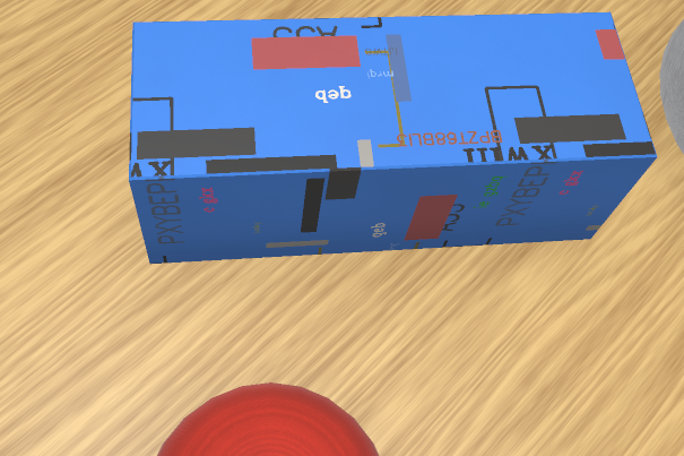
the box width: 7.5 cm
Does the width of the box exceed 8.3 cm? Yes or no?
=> No
